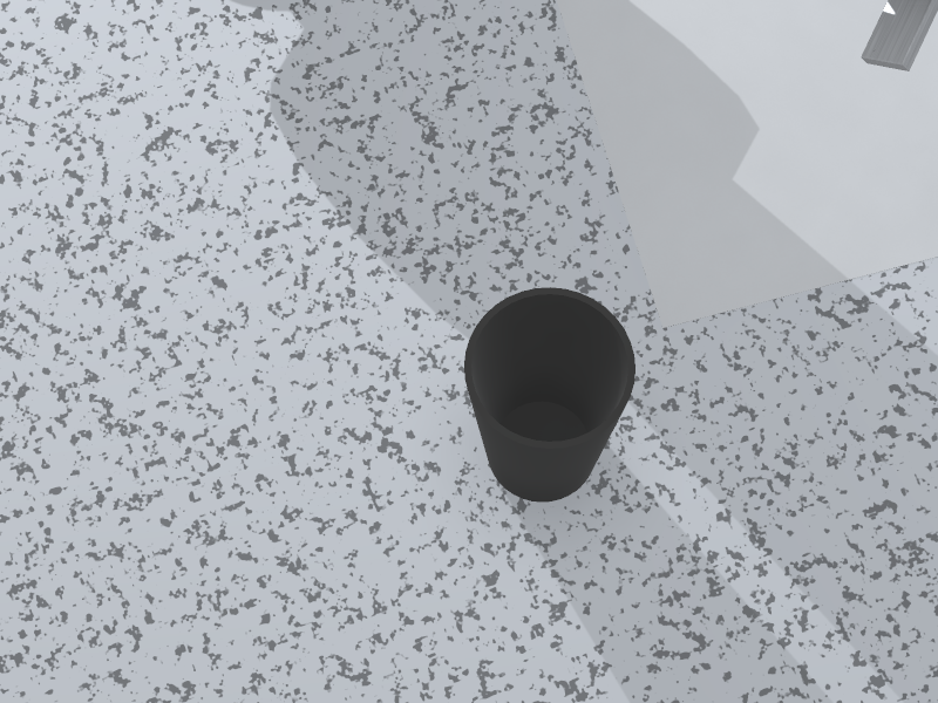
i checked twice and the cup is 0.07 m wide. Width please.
0.07 m.

